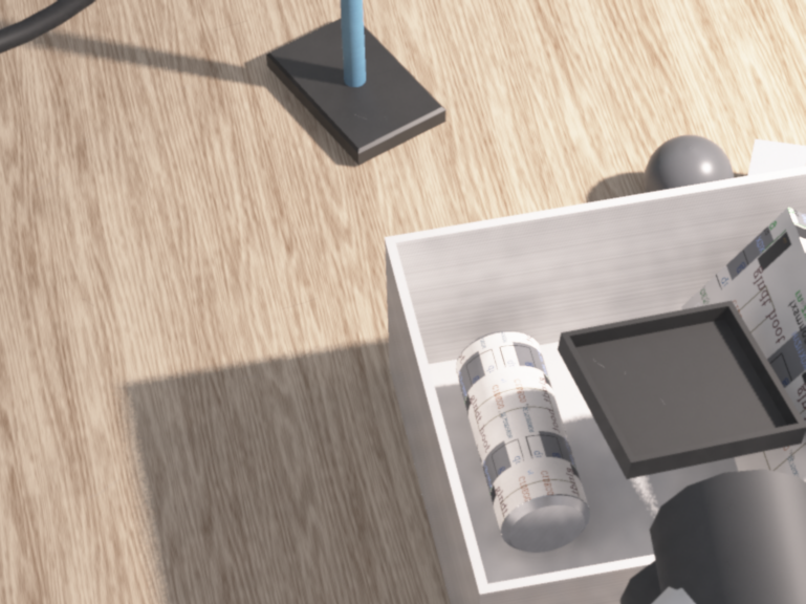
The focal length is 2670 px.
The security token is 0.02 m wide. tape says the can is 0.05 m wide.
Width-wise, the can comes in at 0.05 m.
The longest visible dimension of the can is 0.14 m.
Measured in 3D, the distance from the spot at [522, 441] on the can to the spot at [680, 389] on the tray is 0.09 m.
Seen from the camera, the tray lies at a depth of 1.48 m.
